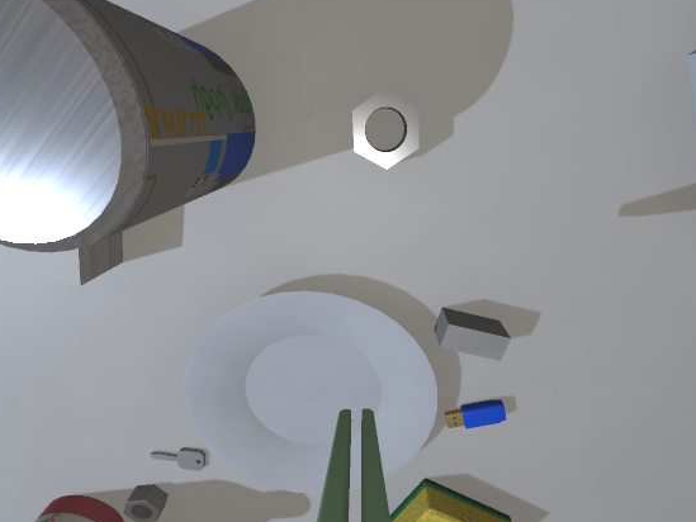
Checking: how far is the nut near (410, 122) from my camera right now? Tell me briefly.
The depth of the nut near (410, 122) is 7.1 inches.
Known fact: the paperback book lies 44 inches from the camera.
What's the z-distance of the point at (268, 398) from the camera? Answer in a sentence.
The camera is separated from the point at (268, 398) by 10.2 inches.
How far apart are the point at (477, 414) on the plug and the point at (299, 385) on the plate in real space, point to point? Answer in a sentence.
A straight line from the point at (477, 414) on the plug to the point at (299, 385) on the plate would be 4.9 inches long.
